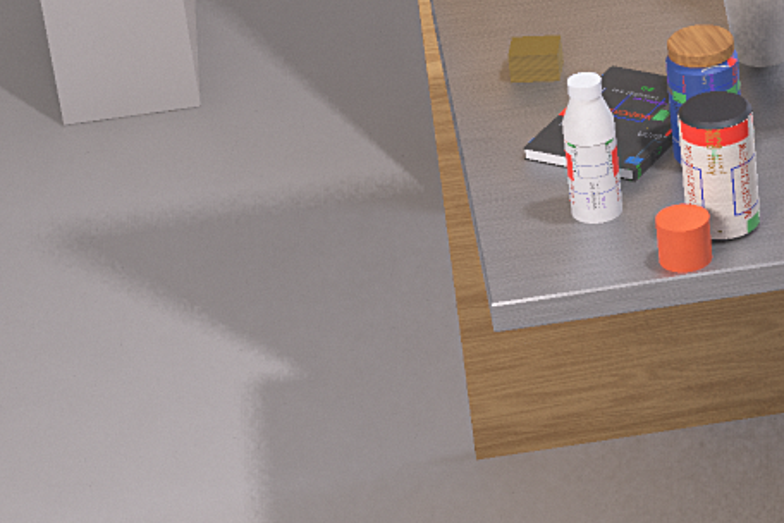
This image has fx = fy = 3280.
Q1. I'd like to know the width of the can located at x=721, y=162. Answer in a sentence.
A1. My estimate is 0.06 m.

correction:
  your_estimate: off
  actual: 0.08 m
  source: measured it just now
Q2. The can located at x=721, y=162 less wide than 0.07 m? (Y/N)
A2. N

